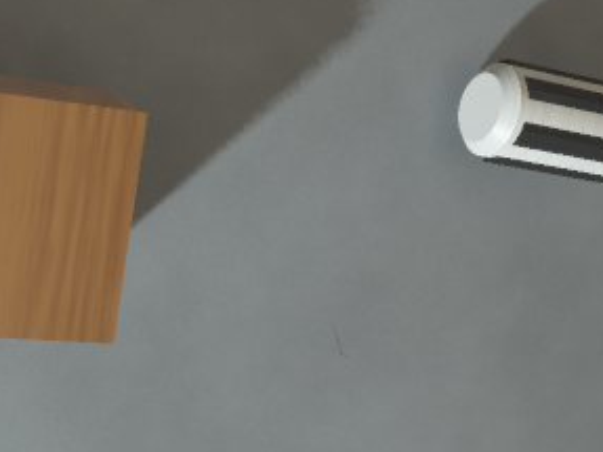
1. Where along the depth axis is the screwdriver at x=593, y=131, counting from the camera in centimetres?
22.7 cm
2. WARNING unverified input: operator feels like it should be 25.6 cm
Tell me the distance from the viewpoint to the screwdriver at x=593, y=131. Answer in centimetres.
22.7 cm
